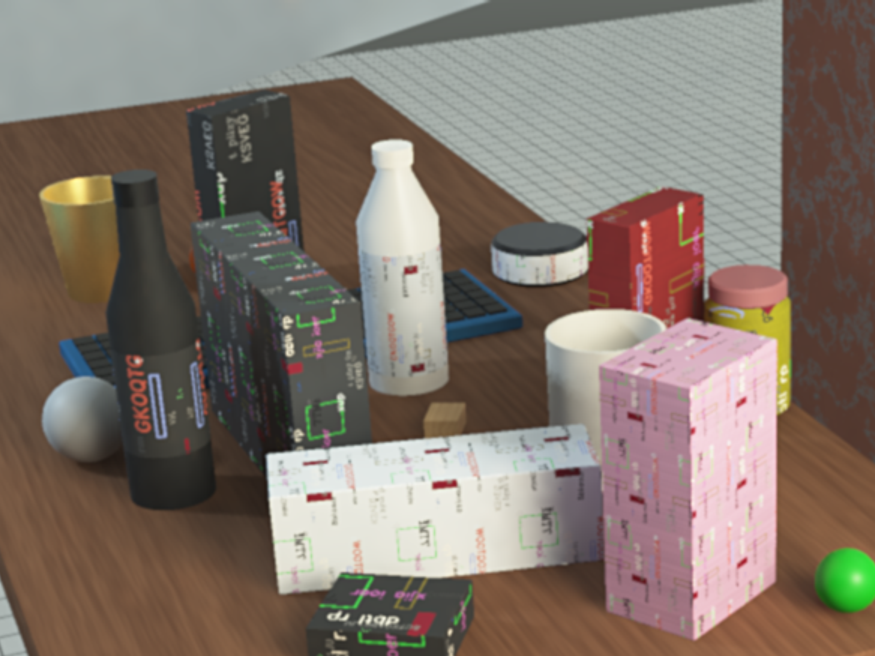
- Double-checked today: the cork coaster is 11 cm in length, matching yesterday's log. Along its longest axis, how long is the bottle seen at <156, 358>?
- 24 cm
